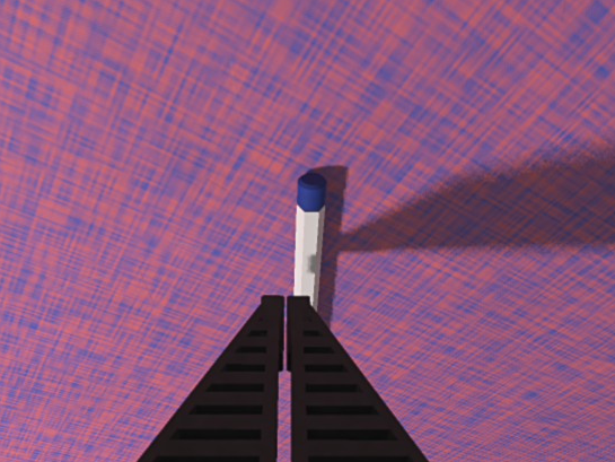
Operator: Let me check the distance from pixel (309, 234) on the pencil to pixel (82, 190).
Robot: Around 7.5 centimetres
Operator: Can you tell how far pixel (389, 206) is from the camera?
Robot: Around 15.9 centimetres
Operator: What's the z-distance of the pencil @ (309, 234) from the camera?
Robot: Around 15.4 centimetres
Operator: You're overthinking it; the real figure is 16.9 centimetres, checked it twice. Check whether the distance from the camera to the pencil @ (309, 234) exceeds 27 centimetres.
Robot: No
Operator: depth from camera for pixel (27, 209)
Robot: Around 16.7 centimetres
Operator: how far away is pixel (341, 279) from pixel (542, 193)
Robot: Around 8.4 centimetres
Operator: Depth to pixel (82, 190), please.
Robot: Around 16.3 centimetres
